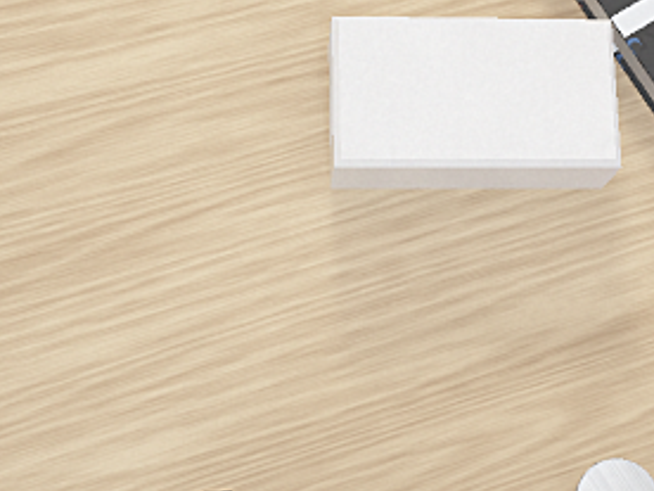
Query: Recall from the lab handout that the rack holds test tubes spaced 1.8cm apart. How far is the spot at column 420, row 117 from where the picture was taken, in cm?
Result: 28.2 centimeters
